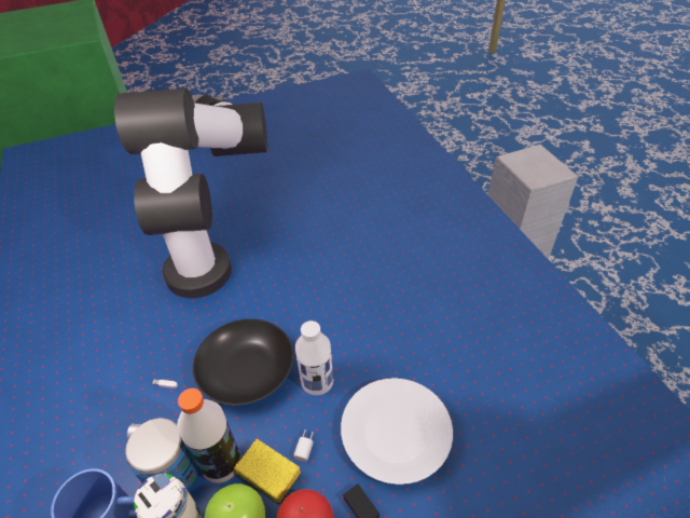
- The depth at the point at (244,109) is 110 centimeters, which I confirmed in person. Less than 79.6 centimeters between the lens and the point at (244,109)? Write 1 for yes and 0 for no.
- 0
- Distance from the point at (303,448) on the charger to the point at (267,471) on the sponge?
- 6.7 centimeters
